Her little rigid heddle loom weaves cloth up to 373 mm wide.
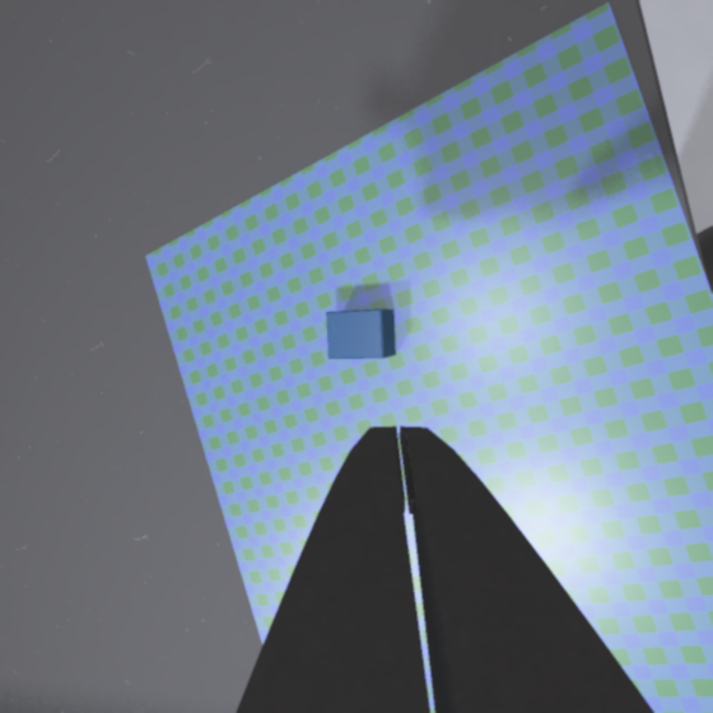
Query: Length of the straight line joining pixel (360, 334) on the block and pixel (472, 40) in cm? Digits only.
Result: 16.7
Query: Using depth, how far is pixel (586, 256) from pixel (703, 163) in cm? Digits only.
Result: 94
